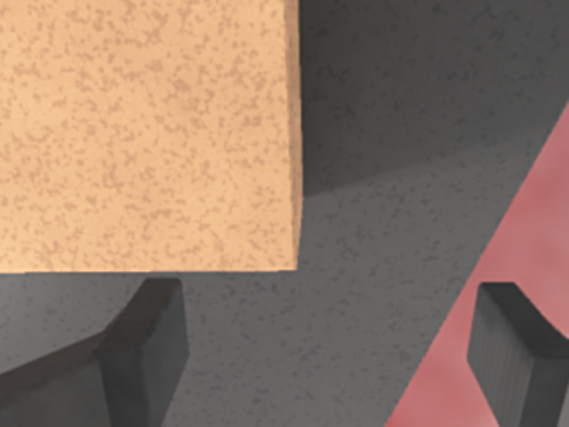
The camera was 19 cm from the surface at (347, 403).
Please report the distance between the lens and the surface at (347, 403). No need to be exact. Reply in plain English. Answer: It's 19 cm.
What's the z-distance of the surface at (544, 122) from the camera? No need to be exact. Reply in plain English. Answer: Depth: 14 cm.
